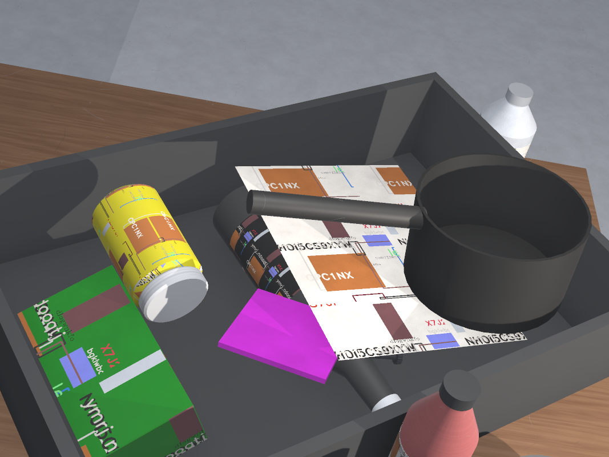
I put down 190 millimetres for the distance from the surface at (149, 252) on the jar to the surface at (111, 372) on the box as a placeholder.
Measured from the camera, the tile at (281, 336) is 865 millimetres away.
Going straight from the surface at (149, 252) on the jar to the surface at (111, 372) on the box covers 110 millimetres.
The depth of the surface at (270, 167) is 1064 millimetres.
